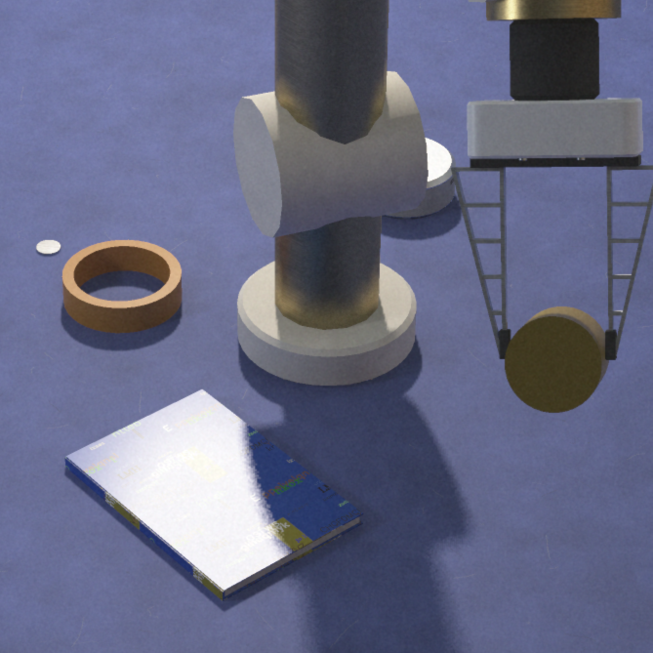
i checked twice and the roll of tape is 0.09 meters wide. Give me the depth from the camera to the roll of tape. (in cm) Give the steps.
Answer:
True size = 9.0 cm (given)
Edges: (62, 286), (181, 286)
Apparent size = 181 - 62 = 119 px
Focal length ~ 2420 px
Distance = focal length * true size / apparent size = 2420 * 9.0 / 119 = 183.0 cm
